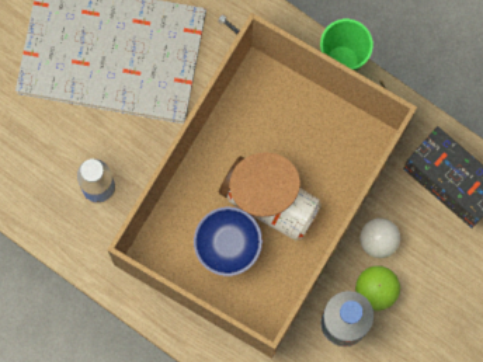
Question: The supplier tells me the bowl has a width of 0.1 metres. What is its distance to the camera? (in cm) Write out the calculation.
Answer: Actual size = 10.0 cm (your figure)
Endpoints: (194, 241), (260, 241)
Size in the image = 260 - 194 = 66 px
Focal length: about 1990 px
Depth = focal length * actual size / size in the image = 1990 * 10.0 / 66 = 301.5 cm
